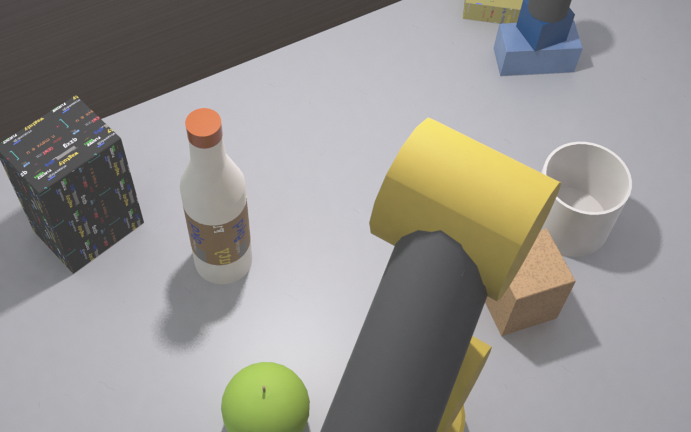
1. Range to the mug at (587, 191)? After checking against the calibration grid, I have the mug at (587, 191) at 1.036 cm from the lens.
It looks closer to 1.036 m, so I'd double-check that 1.036 cm.
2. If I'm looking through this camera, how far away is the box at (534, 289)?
Its depth is about 0.885 m.
